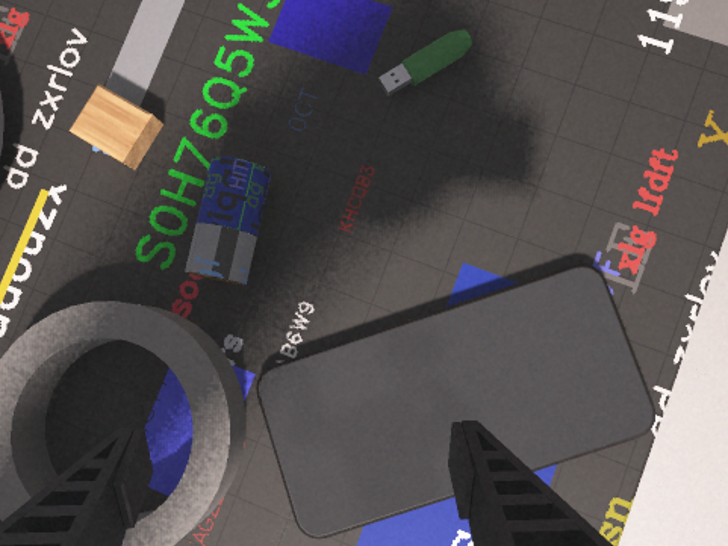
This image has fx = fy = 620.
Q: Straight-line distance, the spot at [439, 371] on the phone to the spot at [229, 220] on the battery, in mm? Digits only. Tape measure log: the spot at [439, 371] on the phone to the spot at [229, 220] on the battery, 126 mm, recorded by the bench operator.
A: 126
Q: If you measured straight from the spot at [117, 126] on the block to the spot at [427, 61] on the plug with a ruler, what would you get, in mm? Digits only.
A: 164
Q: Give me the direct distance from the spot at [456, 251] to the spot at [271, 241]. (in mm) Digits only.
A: 97
